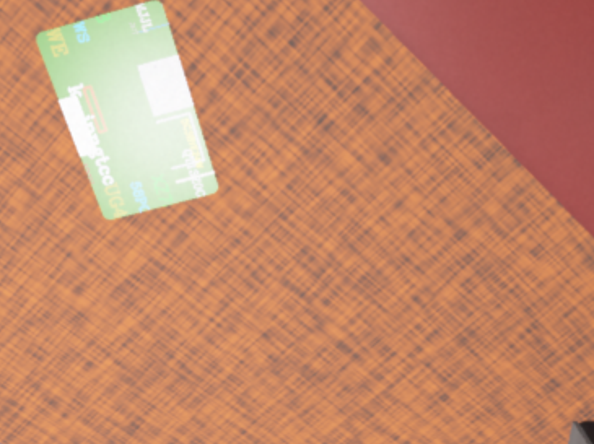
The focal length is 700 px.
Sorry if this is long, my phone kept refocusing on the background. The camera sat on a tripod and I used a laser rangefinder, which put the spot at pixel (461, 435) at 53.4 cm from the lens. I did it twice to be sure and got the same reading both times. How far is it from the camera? 53.4 cm
